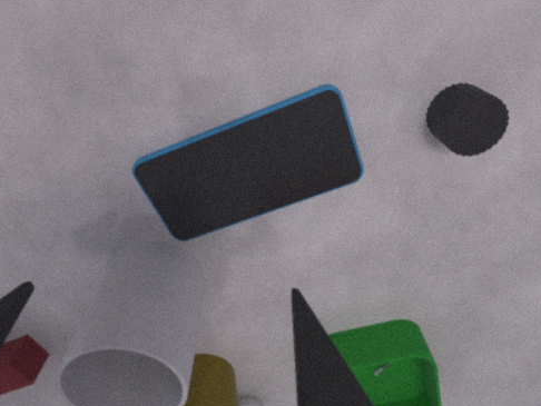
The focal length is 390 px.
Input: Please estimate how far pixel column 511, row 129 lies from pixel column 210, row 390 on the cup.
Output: Around 30.7cm.
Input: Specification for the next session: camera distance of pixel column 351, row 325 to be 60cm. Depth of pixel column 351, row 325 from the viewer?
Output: Around 35.7cm.
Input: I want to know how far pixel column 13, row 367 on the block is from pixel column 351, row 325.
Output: Around 29.4cm.
